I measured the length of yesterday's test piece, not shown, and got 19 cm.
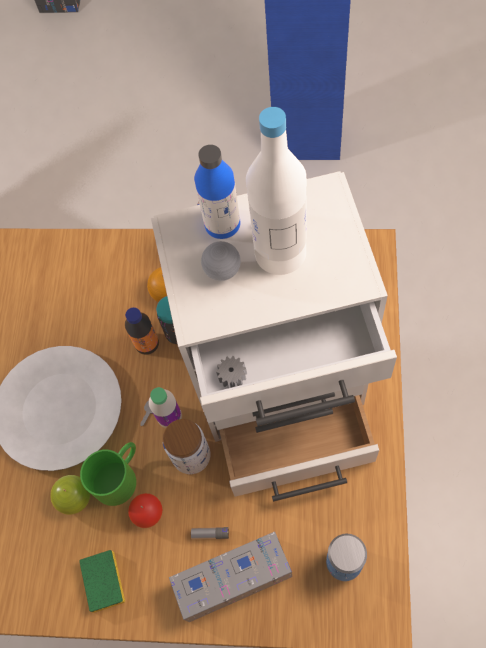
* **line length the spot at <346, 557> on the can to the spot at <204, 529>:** 28 cm.
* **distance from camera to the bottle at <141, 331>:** 151 cm.
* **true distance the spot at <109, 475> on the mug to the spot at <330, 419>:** 45 cm.
